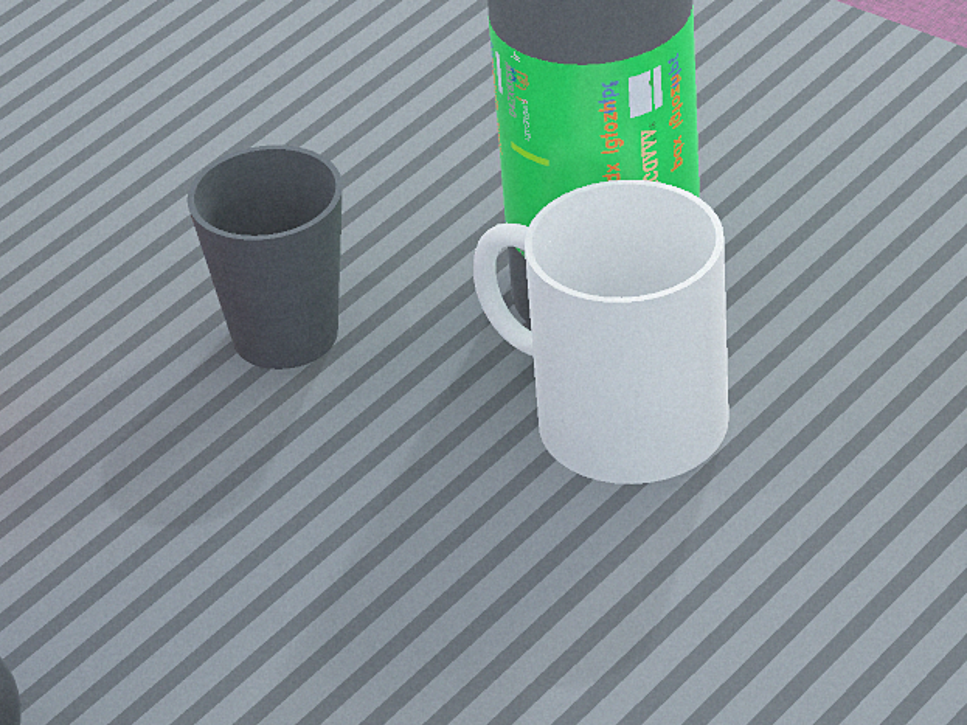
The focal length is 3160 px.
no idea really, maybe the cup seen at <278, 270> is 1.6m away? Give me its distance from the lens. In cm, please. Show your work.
Actual size ≈ 6.0 cm
Edge pixels: (205, 256), (339, 256)
Apparent size = 339 - 205 = 134 px
Depth = focal length * actual size / apparent size = 3160 * 6.0 / 134 = 141.5 cm
